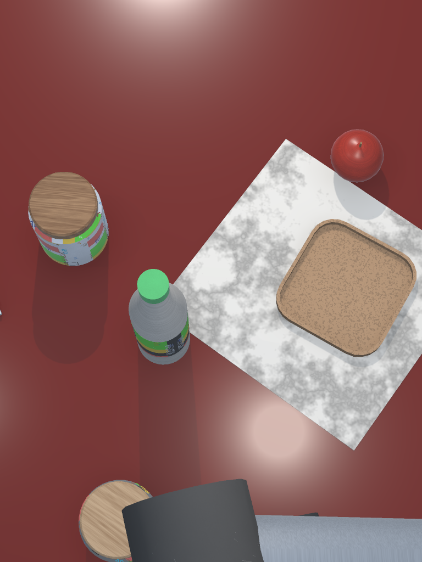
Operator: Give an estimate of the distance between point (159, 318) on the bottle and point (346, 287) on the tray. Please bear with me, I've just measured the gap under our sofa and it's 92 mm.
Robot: About 276 mm.
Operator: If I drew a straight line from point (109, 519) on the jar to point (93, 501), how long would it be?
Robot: About 24 mm.
